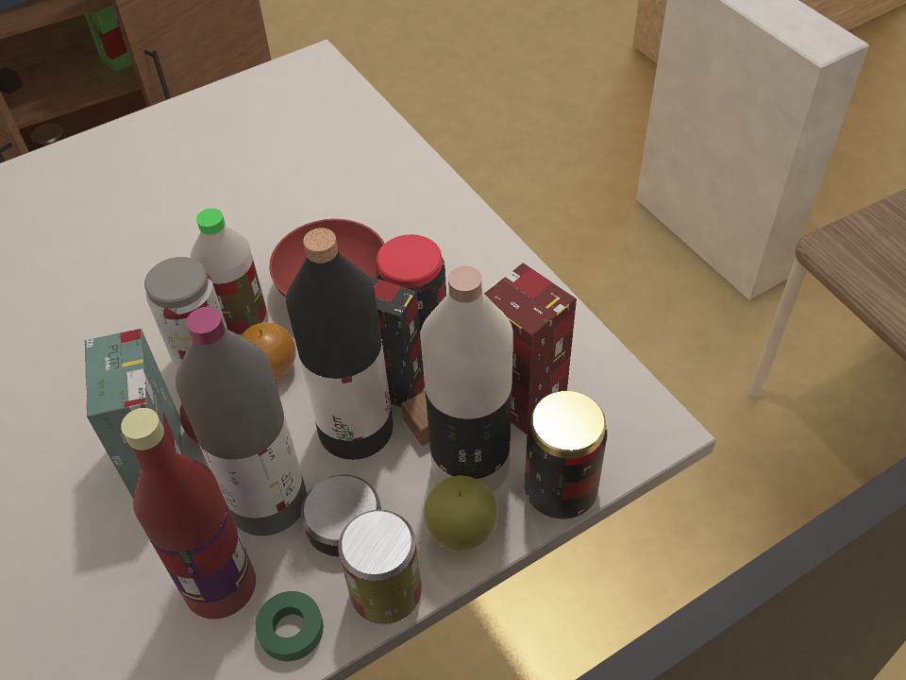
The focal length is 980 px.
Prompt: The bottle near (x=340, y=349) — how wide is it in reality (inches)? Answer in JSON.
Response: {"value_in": 3.3}

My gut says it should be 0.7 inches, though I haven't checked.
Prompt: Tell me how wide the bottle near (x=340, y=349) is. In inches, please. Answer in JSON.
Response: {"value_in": 3.3}

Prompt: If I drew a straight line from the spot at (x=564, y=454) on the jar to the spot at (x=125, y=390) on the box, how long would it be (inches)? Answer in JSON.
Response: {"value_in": 17.5}

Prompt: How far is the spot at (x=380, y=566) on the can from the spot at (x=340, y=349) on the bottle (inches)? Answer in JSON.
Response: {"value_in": 8.3}

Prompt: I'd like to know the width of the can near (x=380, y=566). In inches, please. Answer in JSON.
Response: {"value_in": 2.8}

